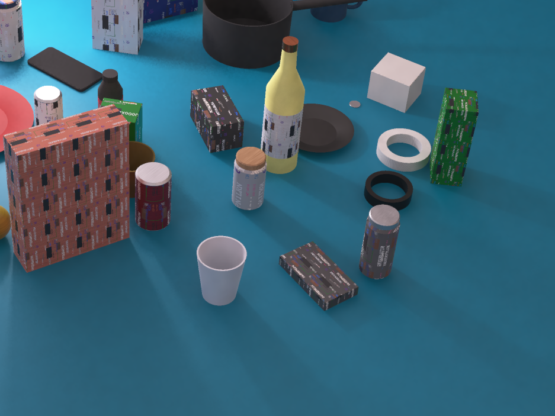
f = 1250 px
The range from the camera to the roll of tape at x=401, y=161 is 2.57m.
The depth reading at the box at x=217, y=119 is 2.52m.
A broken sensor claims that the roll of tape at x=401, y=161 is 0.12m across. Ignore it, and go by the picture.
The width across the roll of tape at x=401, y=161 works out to 0.11m.
